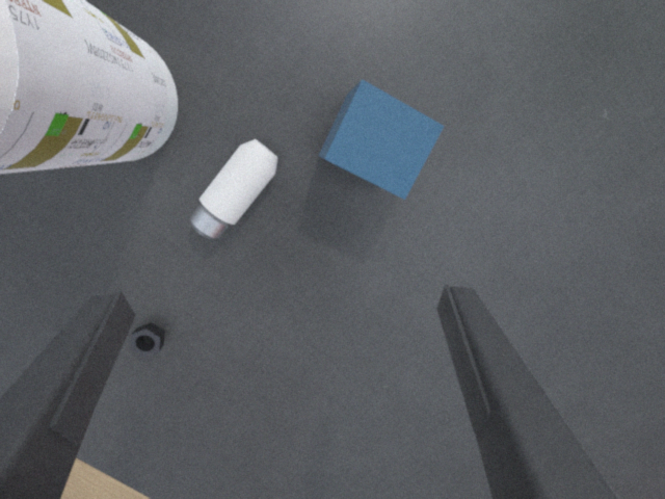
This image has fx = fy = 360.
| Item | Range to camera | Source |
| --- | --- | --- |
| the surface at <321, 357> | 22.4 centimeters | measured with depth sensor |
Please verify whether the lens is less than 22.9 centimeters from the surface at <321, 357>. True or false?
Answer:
True.
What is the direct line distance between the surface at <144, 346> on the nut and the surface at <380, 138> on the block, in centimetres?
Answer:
It comes to 17.2 centimeters.
